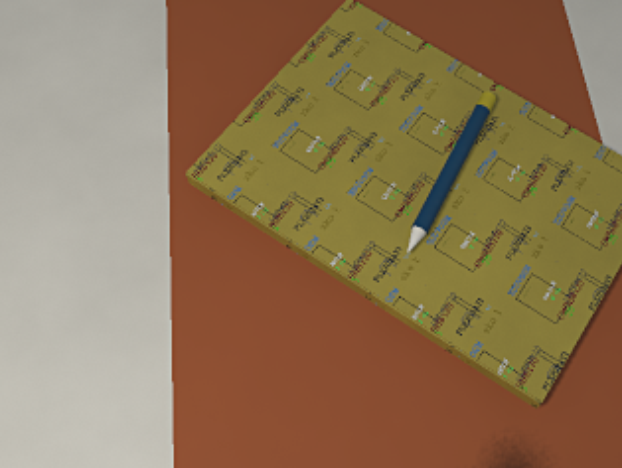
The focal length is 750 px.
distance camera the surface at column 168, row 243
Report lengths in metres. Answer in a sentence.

I'd say 0.416 meters.

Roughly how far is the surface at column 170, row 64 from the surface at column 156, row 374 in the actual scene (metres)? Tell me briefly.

About 0.188 meters.

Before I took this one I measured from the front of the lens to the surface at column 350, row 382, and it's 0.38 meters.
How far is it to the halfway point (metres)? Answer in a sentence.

Going by the figure you gave, it's 0.19 meters.

